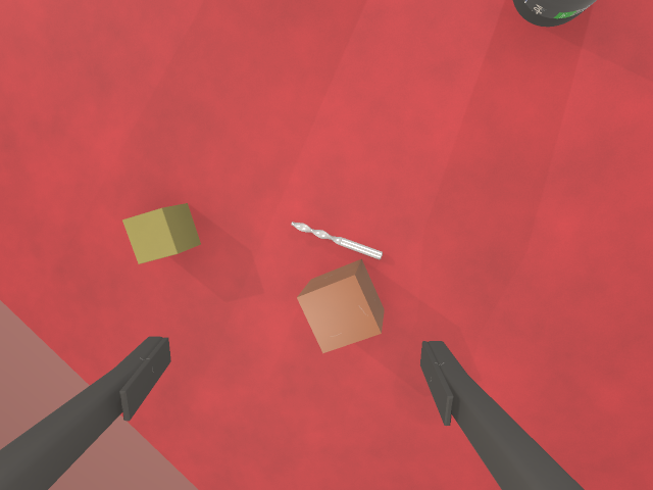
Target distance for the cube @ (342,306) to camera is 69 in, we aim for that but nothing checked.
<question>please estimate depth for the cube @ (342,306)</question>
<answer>10.4 in</answer>
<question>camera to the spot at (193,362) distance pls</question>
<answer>13.7 in</answer>
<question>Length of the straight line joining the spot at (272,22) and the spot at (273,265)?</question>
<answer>7 in</answer>
